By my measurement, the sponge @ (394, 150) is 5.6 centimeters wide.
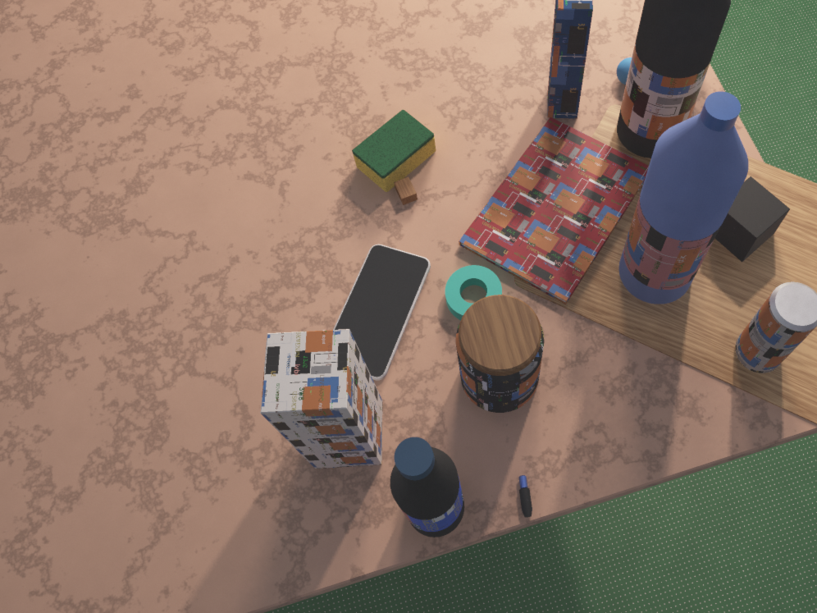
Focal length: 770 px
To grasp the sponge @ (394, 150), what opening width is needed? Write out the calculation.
Physical size ≈ 5.6 cm (your figure)
So the width is 5.6 cm.
